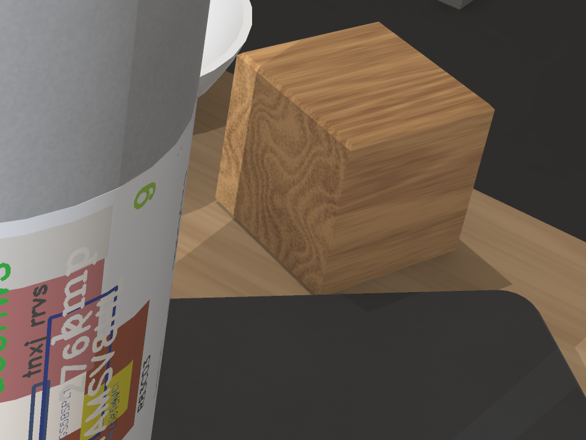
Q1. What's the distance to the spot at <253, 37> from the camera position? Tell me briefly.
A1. Around 246.5 cm.

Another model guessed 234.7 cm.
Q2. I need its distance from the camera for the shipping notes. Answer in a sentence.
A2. The depth is 246.5 cm.

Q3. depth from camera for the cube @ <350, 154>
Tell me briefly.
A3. Close to 41.5 cm.

